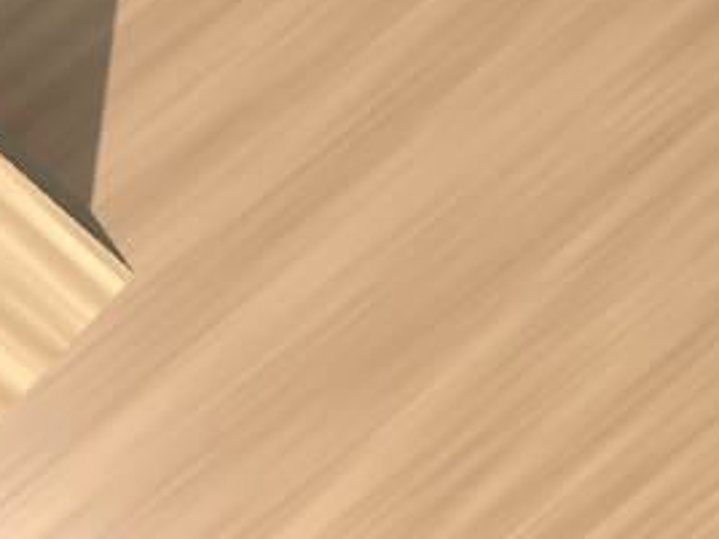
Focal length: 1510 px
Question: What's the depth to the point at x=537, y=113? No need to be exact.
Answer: The point at x=537, y=113 sits about 0.25 meters away.

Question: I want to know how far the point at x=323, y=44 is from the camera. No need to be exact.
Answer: Roughly 0.23 meters.

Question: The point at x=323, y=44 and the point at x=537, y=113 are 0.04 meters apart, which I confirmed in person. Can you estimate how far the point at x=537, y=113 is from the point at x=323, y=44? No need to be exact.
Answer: It's 0.04 meters.

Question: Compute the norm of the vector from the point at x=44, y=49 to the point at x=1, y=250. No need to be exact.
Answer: 0.05 meters

